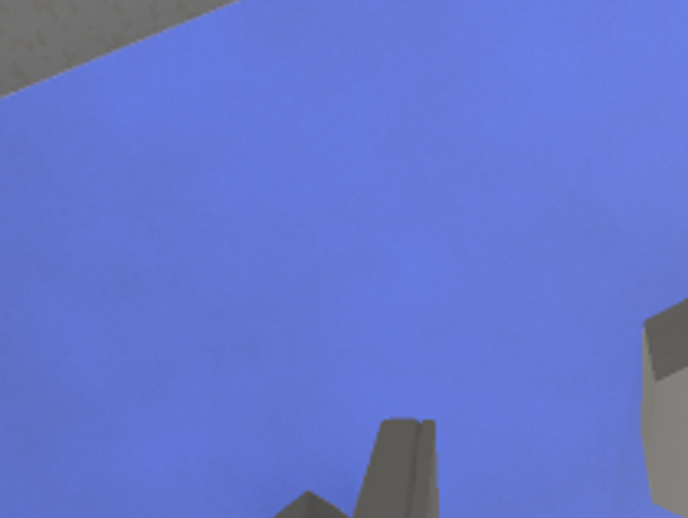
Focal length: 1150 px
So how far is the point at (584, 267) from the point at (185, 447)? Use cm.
Straight line: 7.9 cm.

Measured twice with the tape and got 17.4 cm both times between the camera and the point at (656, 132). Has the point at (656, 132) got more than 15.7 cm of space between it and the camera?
yes

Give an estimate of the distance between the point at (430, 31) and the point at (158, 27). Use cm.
It comes to 4.2 cm.

